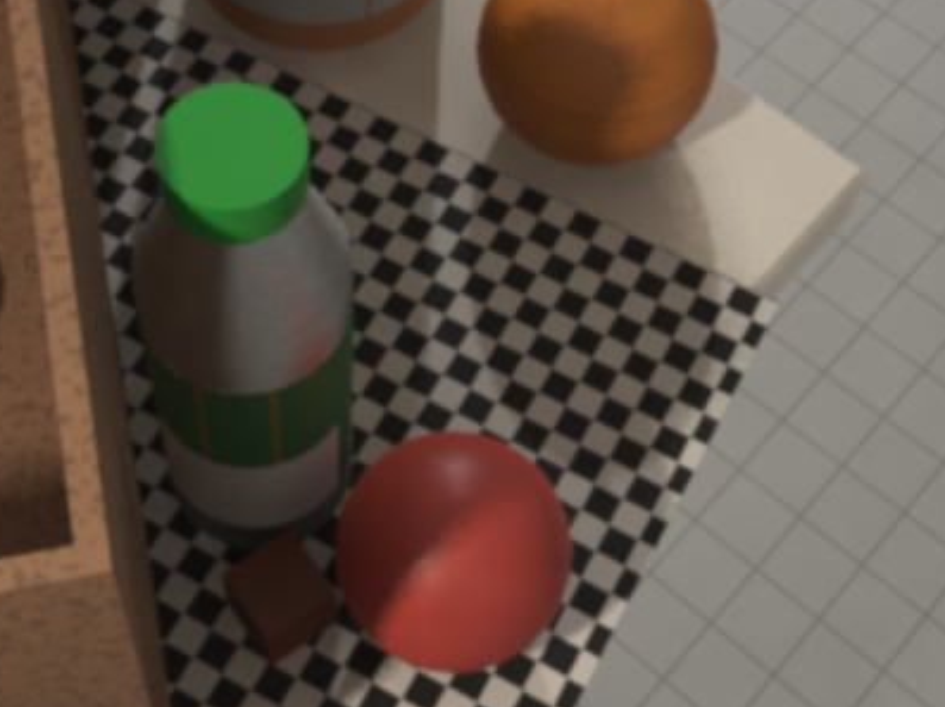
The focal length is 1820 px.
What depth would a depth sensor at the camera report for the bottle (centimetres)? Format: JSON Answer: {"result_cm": 37.3}
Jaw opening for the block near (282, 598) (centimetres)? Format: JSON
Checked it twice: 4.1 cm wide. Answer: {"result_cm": 4.1}
